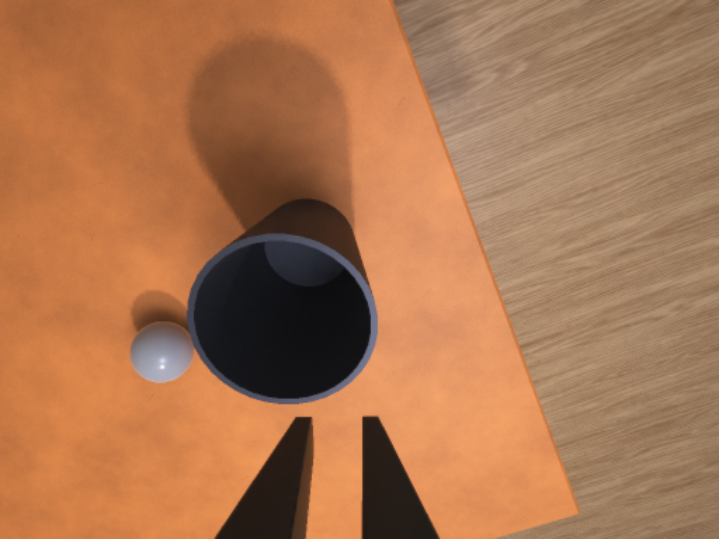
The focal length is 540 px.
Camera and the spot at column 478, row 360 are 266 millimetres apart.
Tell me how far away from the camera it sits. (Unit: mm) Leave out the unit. 266
